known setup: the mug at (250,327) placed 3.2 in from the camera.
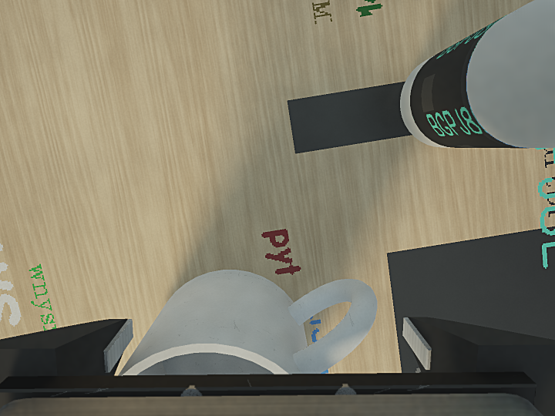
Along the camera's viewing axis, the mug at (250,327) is 3.2 in out.
